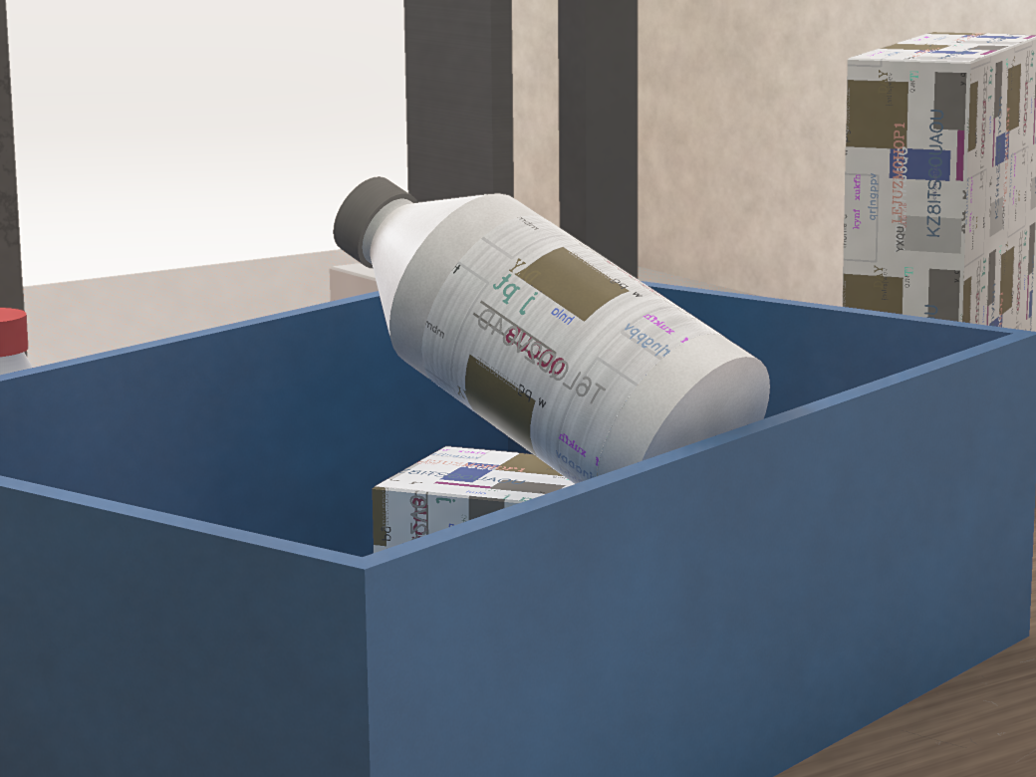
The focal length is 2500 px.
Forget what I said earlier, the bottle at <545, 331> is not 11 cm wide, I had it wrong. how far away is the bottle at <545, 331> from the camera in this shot Approximately 81.1 cm.
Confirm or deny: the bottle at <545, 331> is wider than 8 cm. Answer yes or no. no
